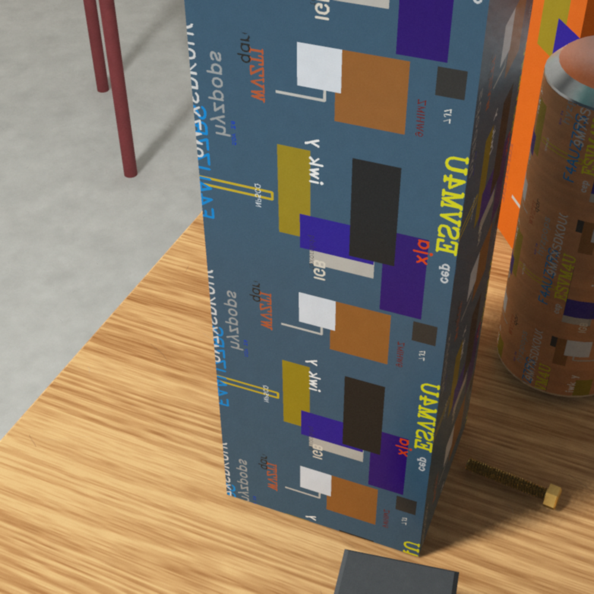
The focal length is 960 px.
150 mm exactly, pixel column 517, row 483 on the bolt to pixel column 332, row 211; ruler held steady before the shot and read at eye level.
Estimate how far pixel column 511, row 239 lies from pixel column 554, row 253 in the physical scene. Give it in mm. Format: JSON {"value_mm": 117}
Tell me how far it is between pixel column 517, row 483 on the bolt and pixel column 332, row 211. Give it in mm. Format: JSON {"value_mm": 150}
